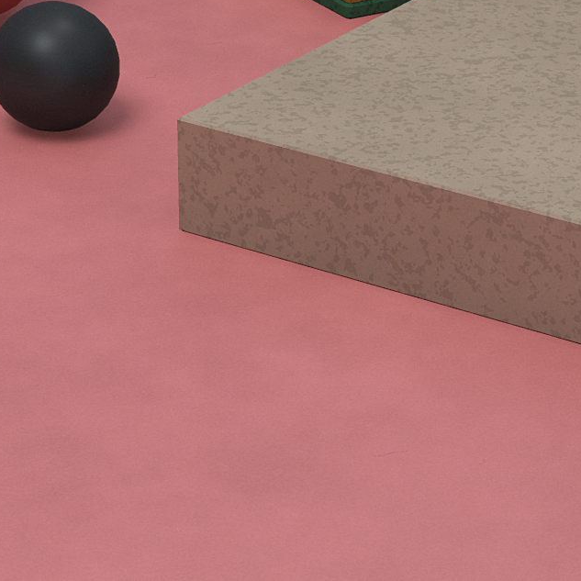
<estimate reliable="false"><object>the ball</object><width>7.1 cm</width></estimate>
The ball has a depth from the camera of 80 cm.
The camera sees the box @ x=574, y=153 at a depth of 72.5 cm.
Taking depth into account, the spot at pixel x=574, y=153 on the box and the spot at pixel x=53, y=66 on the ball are 18.2 cm apart.
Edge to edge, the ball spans 4.2 cm.
